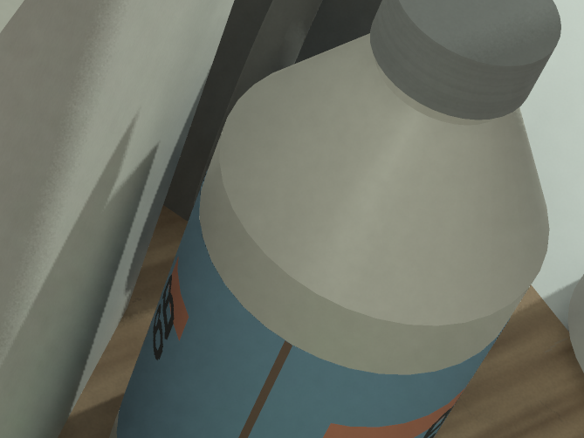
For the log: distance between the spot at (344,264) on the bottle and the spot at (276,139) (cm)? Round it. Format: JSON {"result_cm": 3}
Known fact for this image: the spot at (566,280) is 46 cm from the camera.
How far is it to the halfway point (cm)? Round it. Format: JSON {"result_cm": 23}
